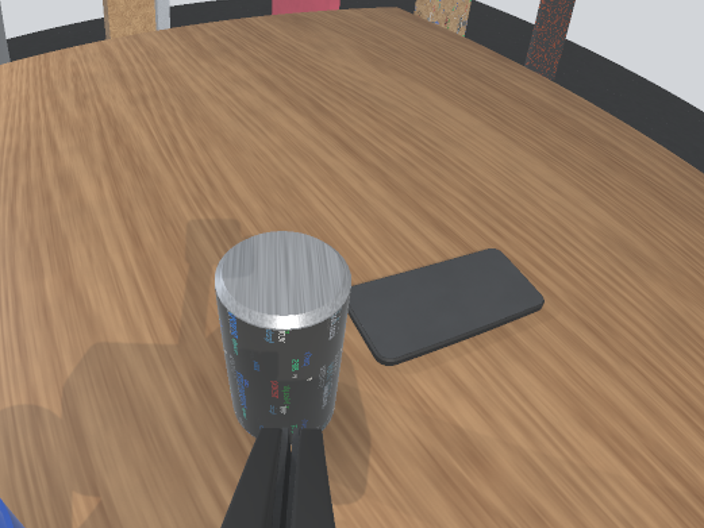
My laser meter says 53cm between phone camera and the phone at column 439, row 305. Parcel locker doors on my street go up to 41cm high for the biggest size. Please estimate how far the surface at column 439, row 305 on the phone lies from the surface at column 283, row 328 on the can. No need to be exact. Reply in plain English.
The distance from the surface at column 439, row 305 on the phone to the surface at column 283, row 328 on the can is 27cm.
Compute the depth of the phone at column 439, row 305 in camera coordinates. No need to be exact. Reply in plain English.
Relative to the camera, the phone at column 439, row 305 sits at a depth of 53cm.
